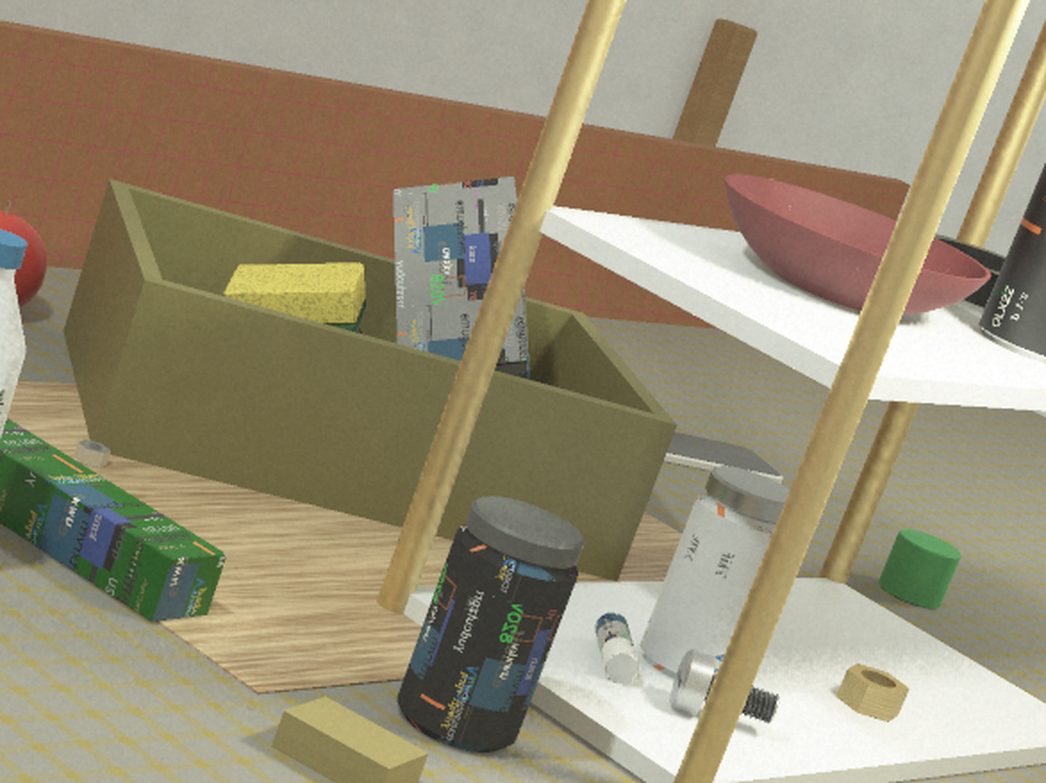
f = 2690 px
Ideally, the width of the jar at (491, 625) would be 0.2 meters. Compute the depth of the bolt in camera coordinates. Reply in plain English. About 1.61 meters from the camera.
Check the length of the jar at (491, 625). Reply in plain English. That's around 0.14 meters.
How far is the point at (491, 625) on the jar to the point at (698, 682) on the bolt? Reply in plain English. Straight line: 0.19 meters.
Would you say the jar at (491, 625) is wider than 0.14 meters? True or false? False.
